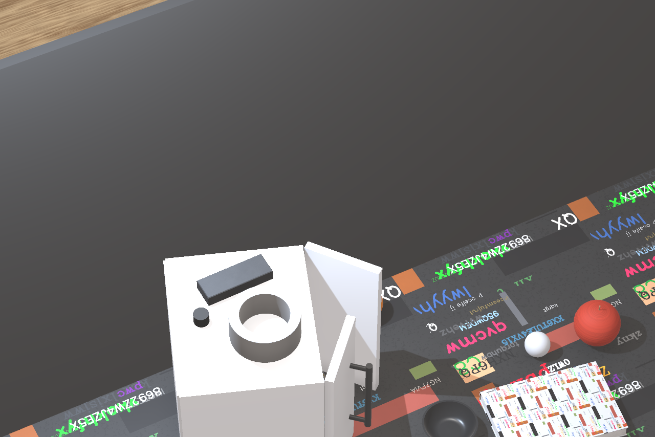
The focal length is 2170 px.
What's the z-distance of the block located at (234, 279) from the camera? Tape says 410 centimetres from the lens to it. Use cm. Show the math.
Distance from the camera ≈ 410.0 cm (given)
Answer: 410.0 cm
